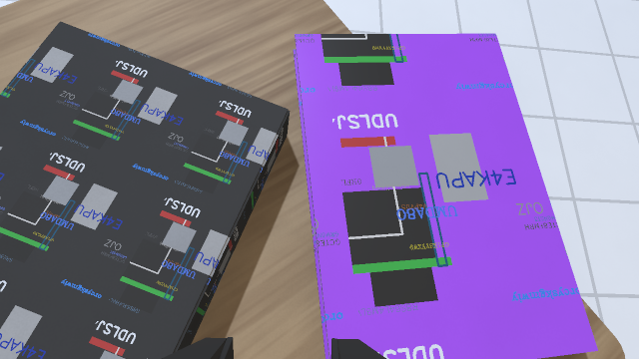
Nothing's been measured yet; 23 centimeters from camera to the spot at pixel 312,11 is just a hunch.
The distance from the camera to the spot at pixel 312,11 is 26.5 centimeters.
